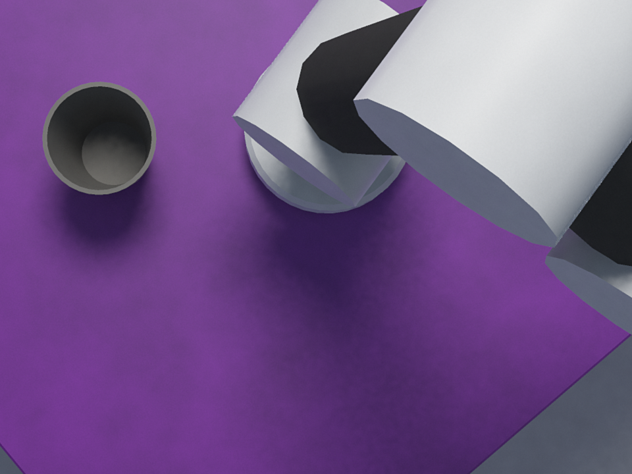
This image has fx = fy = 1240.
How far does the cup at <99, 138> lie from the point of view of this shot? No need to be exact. 90 centimeters.
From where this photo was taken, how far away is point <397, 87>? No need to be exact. 43 centimeters.
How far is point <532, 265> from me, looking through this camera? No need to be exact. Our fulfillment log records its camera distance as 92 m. I think there's been a mix-up: it looks like 92 centimeters, not 92 m.
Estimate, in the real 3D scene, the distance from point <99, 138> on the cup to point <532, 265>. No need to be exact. 33 centimeters.
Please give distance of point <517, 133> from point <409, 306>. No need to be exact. 50 centimeters.
